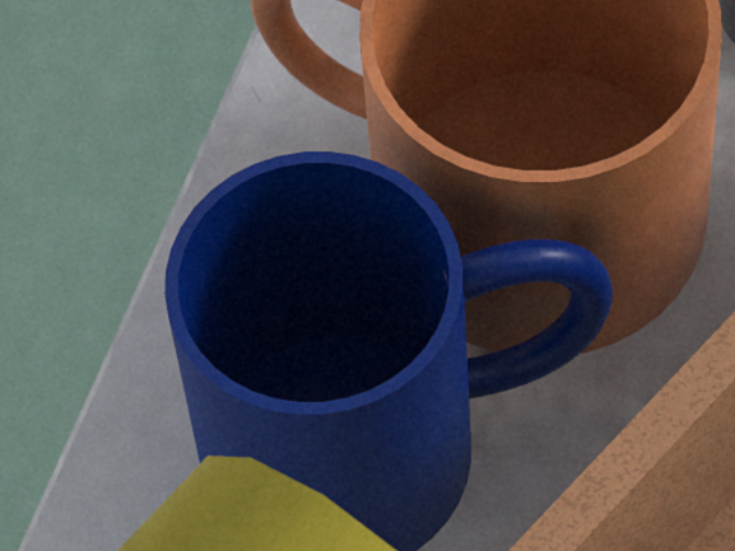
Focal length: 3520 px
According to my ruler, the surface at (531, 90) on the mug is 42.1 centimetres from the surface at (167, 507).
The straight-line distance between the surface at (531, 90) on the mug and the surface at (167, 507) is 42.1 centimetres.
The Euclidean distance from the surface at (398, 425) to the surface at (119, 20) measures 74.8 centimetres.
